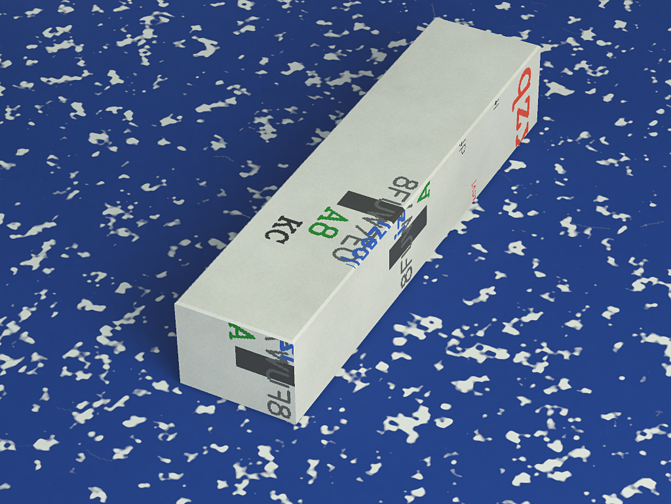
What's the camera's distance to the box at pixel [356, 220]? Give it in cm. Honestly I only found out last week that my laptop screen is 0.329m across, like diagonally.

71.9 cm

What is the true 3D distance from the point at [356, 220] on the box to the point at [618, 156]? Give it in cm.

12.9 cm

